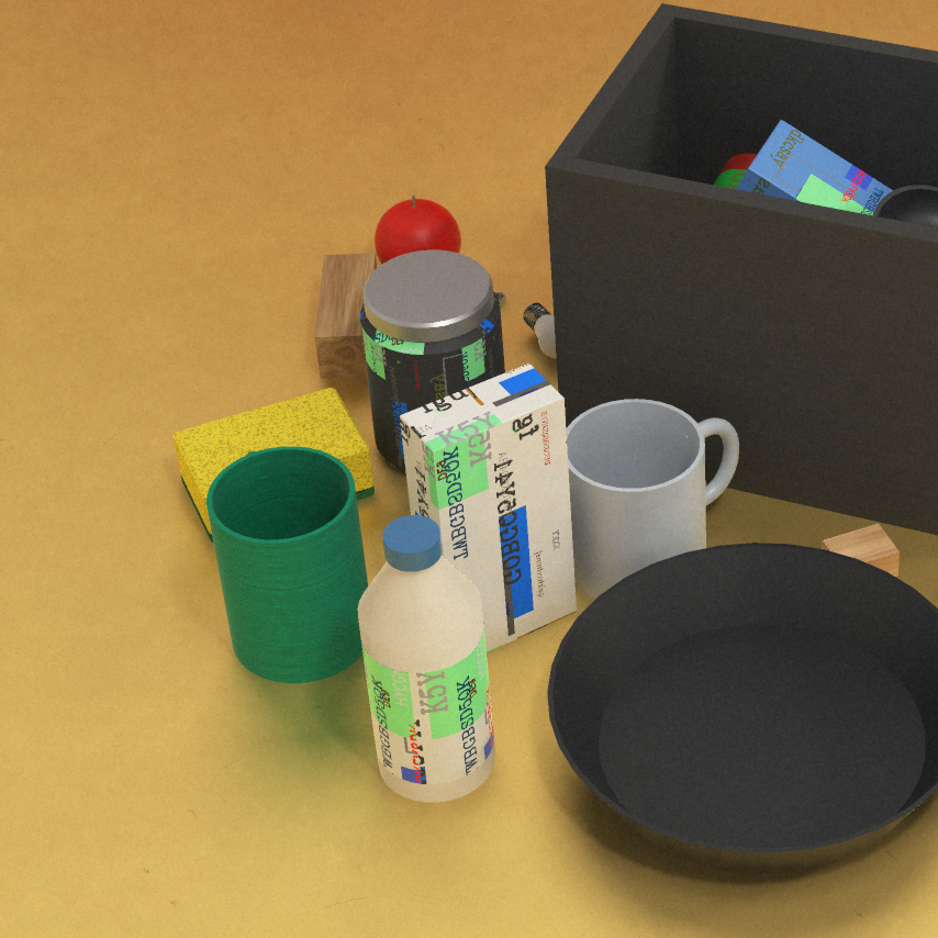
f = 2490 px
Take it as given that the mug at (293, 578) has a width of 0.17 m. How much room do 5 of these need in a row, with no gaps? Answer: 0.85 m.
